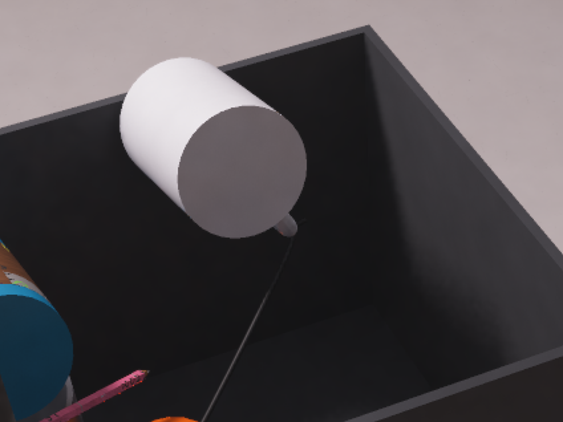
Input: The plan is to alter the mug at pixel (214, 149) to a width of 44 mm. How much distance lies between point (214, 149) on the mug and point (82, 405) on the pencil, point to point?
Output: 151 mm.
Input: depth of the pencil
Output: 918 mm.
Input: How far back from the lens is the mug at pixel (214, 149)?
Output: 915 mm.
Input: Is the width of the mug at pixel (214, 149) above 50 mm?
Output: Yes.
